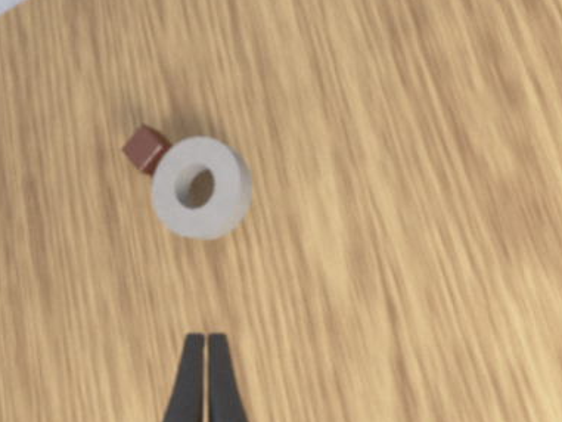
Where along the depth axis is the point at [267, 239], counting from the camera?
~42.3 cm.
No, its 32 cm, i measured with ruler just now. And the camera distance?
32 cm.
